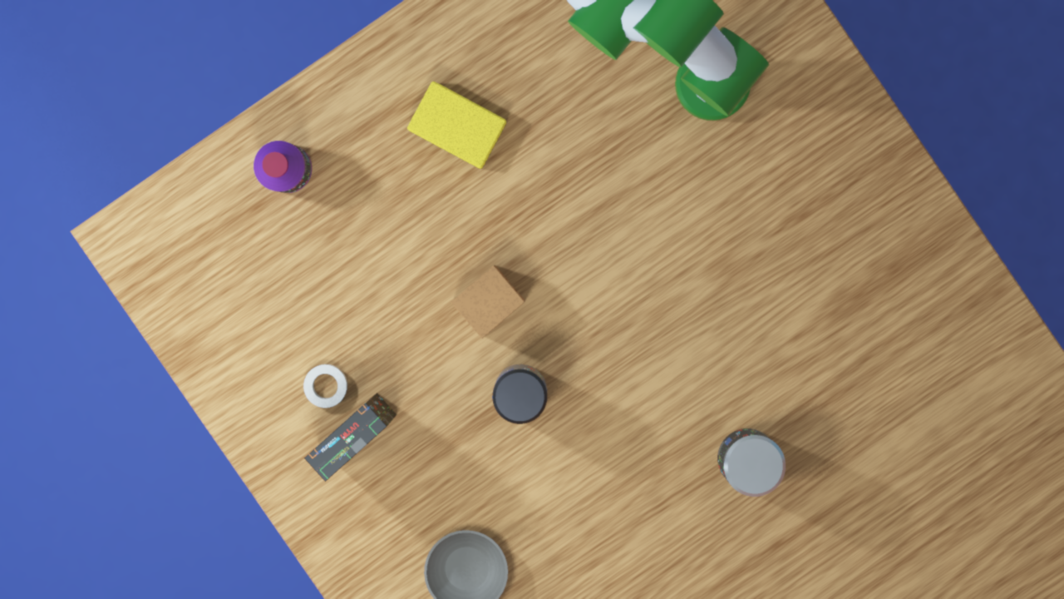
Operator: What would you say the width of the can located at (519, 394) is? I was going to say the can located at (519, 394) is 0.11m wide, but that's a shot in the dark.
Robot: Approx. 0.07m
